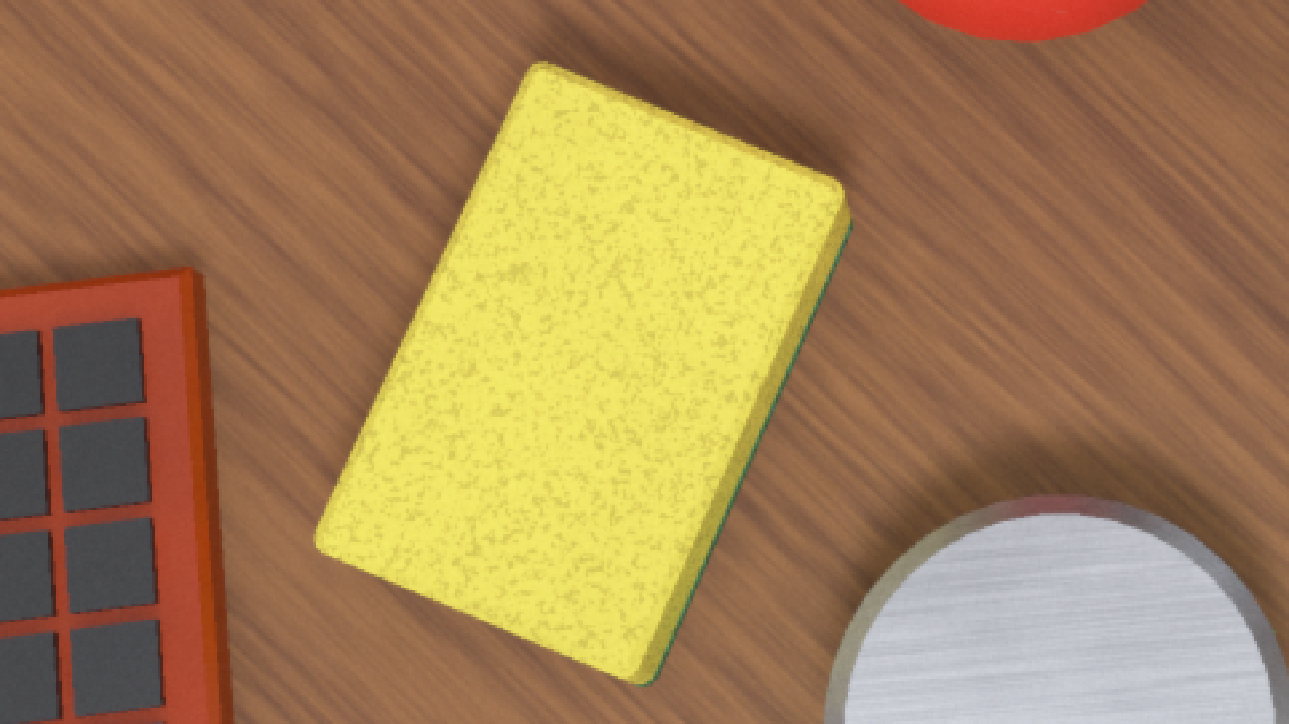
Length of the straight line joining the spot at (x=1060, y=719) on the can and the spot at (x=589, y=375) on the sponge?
around 10.7 centimeters
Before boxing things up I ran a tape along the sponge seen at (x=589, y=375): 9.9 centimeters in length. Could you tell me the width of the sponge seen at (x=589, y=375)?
around 6.8 centimeters
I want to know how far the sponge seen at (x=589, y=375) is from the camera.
around 61.5 centimeters
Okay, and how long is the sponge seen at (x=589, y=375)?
9.9 centimeters
